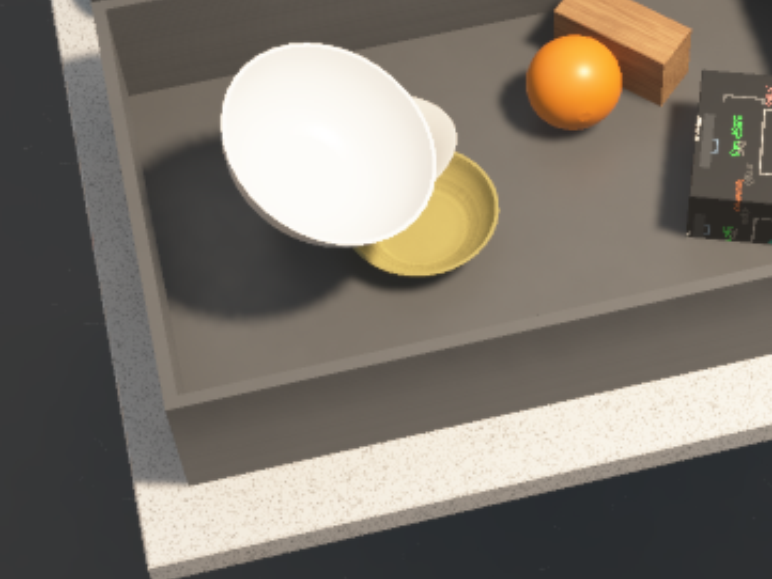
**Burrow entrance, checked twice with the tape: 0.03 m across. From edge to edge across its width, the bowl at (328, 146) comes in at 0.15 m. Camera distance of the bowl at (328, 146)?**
1.58 m

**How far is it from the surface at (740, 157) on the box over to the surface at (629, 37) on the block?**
0.14 m

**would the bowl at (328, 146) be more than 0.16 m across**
no

